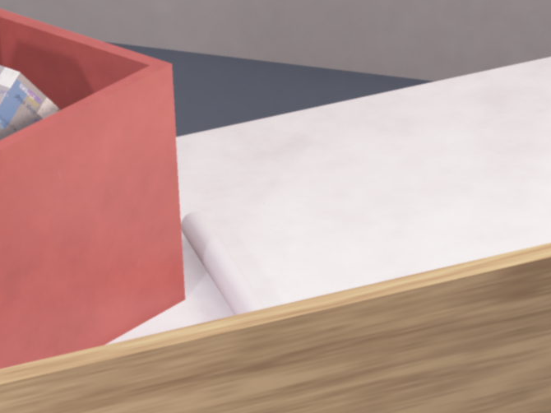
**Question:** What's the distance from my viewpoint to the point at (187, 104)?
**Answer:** 5.97 m

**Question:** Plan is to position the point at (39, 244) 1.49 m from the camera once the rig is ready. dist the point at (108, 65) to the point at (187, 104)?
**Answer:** 2.57 m

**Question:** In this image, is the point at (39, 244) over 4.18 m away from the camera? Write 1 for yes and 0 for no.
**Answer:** 0

